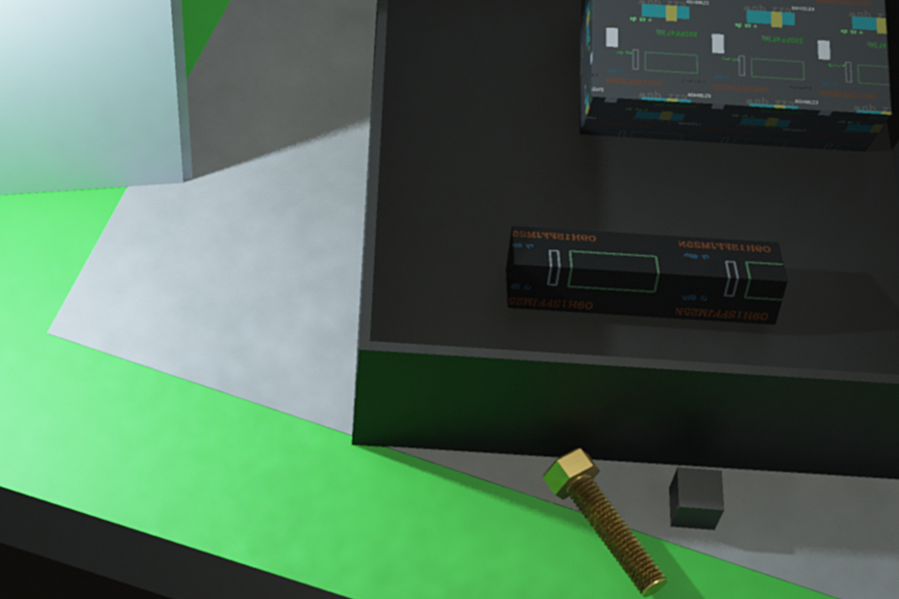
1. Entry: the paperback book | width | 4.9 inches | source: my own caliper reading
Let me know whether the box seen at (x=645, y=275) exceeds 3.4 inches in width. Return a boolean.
false
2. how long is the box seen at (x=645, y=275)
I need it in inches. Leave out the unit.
7.5
